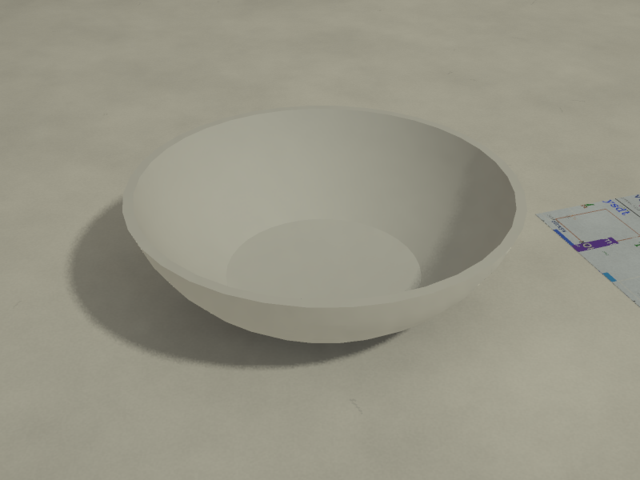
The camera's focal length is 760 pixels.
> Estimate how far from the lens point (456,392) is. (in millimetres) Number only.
206
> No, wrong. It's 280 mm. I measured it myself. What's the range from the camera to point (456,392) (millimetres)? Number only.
280
